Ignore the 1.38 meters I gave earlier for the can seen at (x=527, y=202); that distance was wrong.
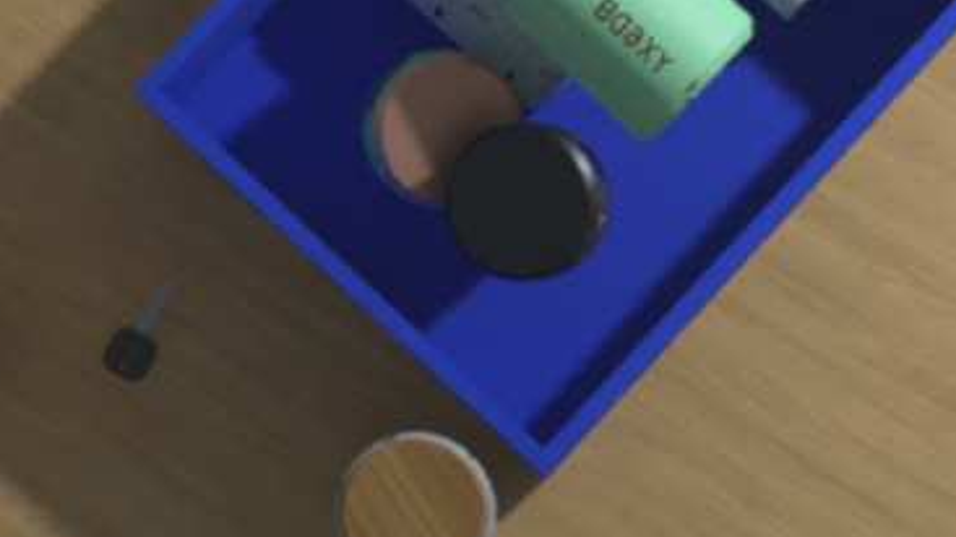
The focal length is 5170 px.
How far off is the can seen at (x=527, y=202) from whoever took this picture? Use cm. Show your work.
Actual size ≈ 8.9 cm
Edge pixels: (444, 202), (608, 202)
Size in the image = 608 − 444 = 164 px
Distance = focal length × actual size / size in the image = 5170 × 8.9 / 164 = 280.6 cm
